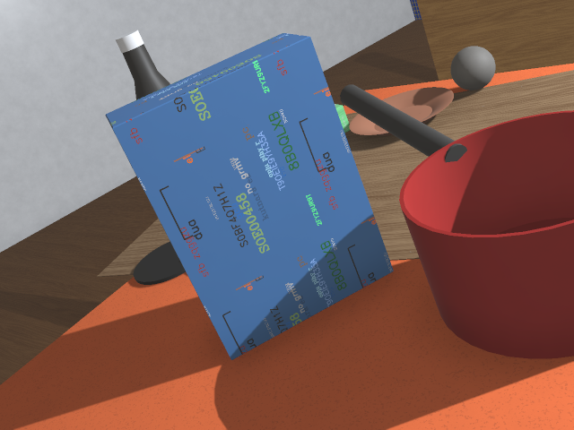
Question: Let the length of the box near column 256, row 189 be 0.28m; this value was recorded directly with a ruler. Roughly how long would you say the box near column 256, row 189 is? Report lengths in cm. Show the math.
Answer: Real size = 28.0 cm, as given
So the length is 28.0 cm.
